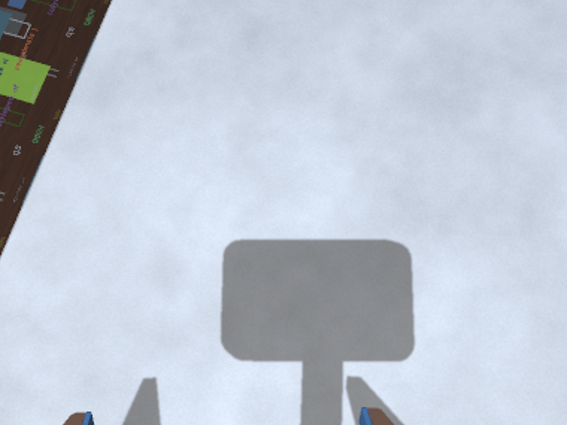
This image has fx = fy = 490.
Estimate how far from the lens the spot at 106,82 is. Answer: 25 centimetres
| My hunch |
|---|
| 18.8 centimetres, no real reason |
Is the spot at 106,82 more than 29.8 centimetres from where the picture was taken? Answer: no
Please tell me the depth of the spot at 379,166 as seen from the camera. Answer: 24.2 centimetres
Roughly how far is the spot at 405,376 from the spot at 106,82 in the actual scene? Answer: 20.1 centimetres
